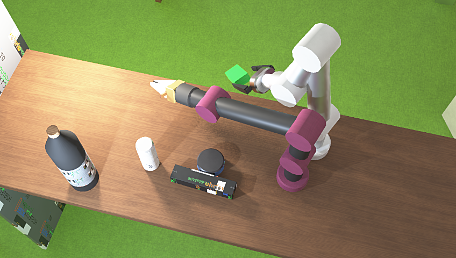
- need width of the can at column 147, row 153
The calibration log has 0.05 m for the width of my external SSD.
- The true width of the can at column 147, row 153 is 0.05 m.
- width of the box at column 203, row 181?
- The true width of the box at column 203, row 181 is 0.05 m.
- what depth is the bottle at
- The bottle is at a depth of 1.32 m.
